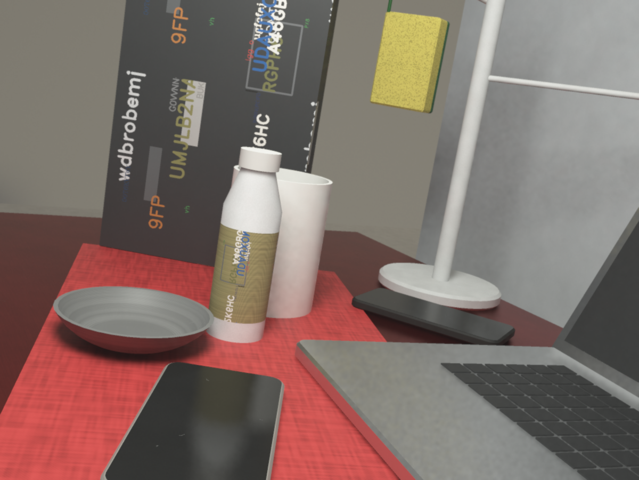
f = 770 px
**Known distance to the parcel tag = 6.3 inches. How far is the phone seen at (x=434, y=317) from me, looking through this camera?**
27.3 inches, roughly.

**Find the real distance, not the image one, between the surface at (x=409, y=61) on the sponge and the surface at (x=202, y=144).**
They're about 9.6 inches apart.

